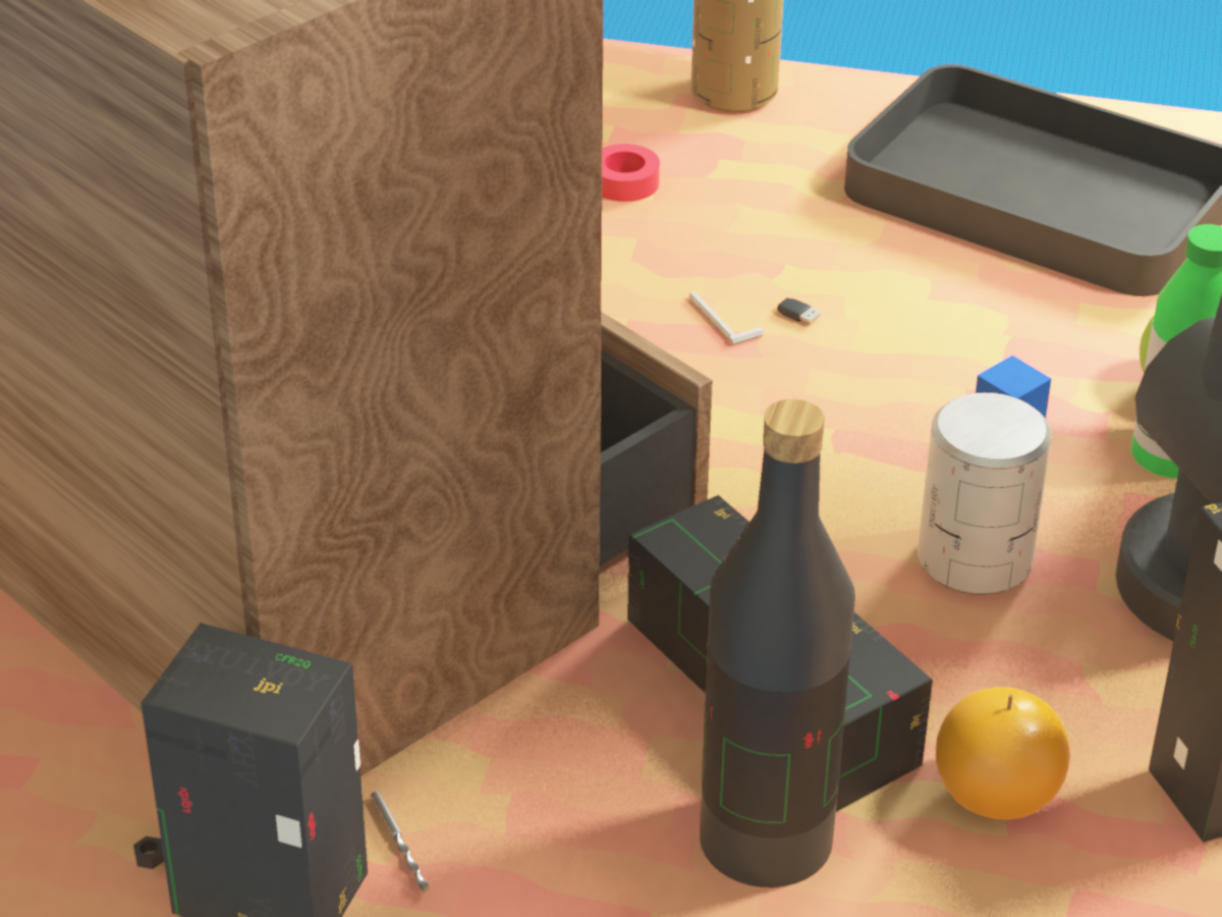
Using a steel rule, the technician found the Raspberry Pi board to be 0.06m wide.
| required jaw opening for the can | 0.07m. |
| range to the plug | 1.83m. |
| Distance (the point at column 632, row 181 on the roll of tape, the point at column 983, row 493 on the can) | 0.51m. |
